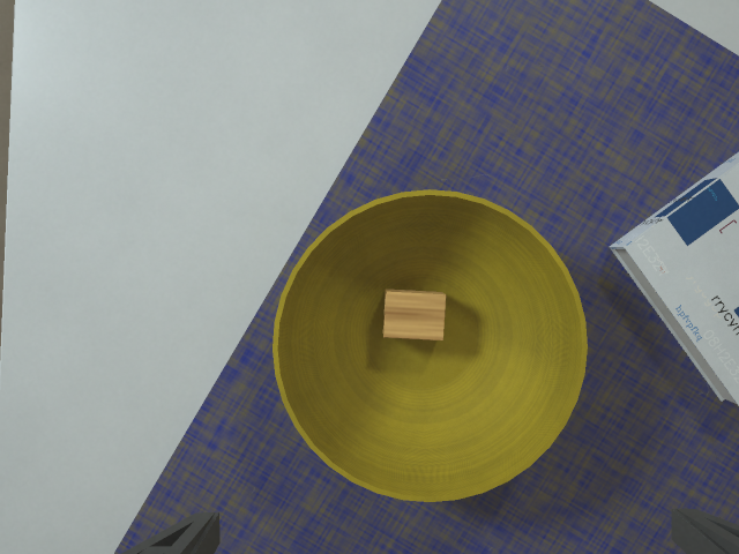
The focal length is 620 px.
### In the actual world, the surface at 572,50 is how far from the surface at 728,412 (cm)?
Roughly 26.2 centimeters.

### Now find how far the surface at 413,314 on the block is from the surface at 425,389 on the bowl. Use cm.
Roughly 5.8 centimeters.

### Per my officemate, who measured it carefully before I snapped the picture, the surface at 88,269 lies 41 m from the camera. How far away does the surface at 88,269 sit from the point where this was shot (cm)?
About 41.4 centimeters, going by the photo. Is 41 m a typo?

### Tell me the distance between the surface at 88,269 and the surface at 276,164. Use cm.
Roughly 14.4 centimeters.

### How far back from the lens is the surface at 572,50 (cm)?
Roughly 40.3 centimeters.

